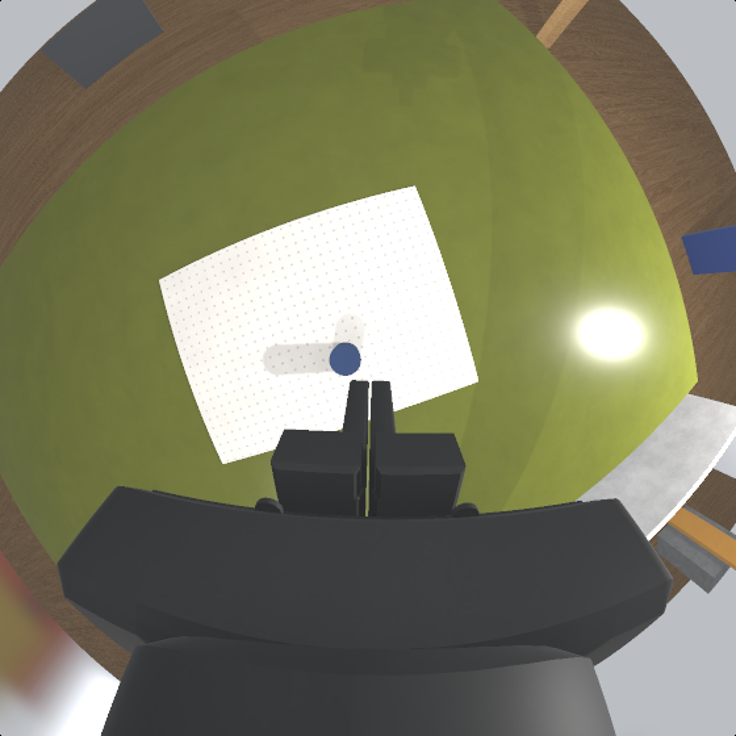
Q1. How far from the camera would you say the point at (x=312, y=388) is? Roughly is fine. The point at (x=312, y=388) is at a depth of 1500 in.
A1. Roughly 17 in. The 1500 in figure must have the wrong number or unit.

